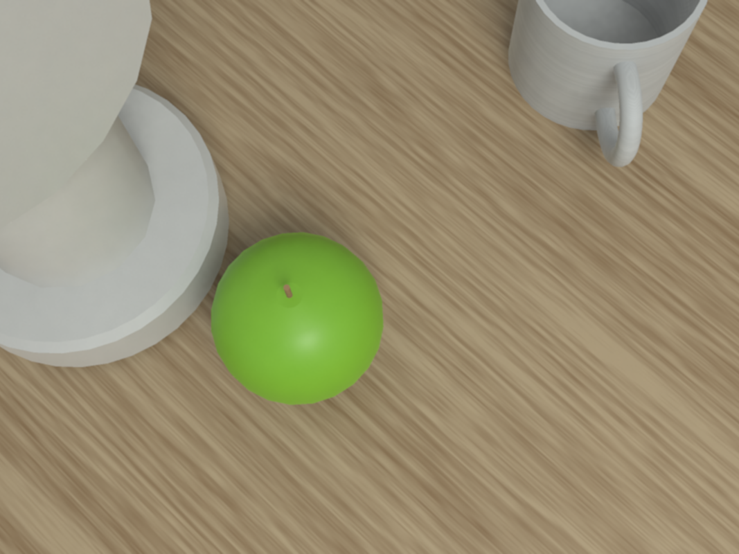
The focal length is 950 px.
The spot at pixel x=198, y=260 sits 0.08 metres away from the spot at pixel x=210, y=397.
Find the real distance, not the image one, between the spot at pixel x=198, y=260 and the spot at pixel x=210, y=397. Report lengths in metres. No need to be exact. 0.08
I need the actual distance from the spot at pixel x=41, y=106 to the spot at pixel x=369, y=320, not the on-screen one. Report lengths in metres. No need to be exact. 0.21
